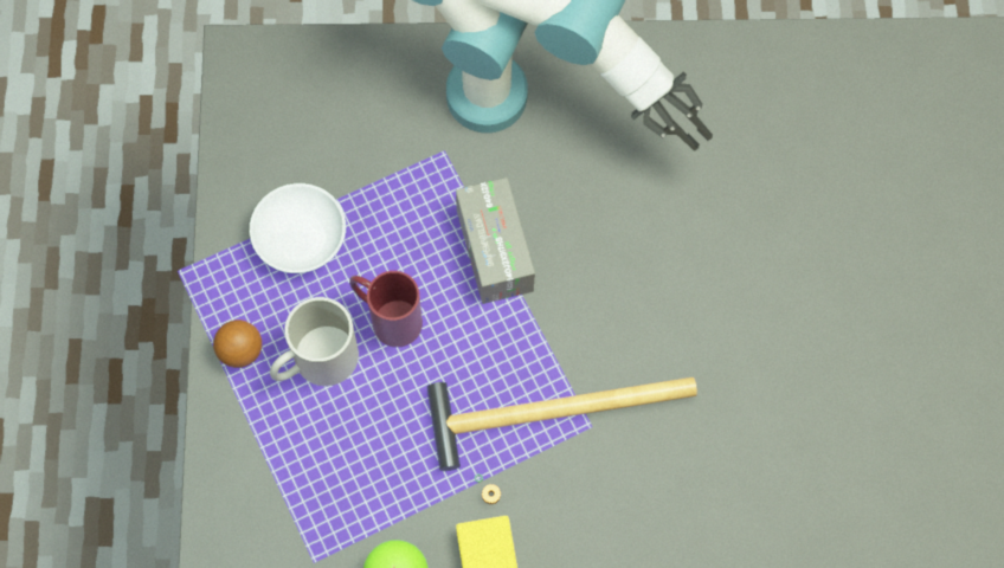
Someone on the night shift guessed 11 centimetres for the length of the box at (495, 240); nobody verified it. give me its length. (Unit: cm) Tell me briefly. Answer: Along its longest axis, the box at (495, 240) measures 15cm.
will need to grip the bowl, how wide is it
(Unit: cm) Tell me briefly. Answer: The physical width of the bowl comes out to 12cm.
